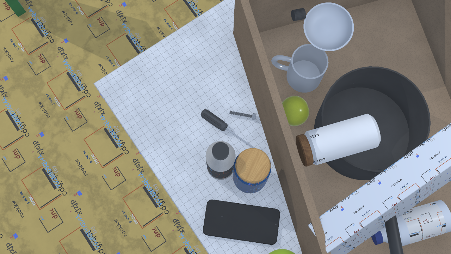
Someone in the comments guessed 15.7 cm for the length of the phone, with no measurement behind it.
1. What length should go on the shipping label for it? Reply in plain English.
The longest visible dimension of the phone is 14.4 cm.
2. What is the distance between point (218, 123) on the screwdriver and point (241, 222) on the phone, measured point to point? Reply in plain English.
The Euclidean distance from point (218, 123) on the screwdriver to point (241, 222) on the phone measures 20 cm.
